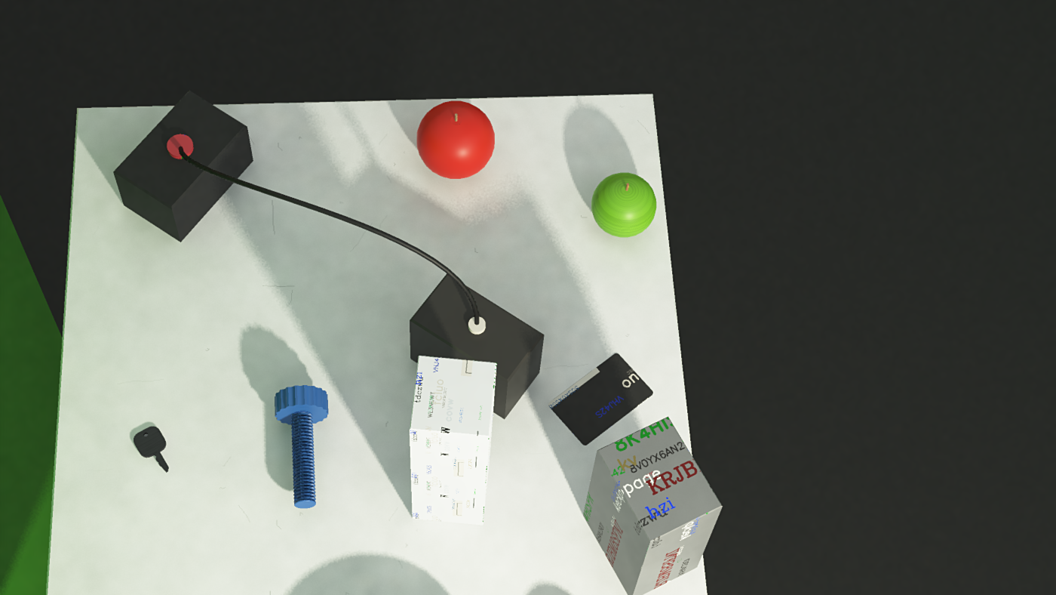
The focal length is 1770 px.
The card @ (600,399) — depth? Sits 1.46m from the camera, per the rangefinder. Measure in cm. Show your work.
Depth = 146.0 cm (as stated)
So the depth is 146.0 cm.
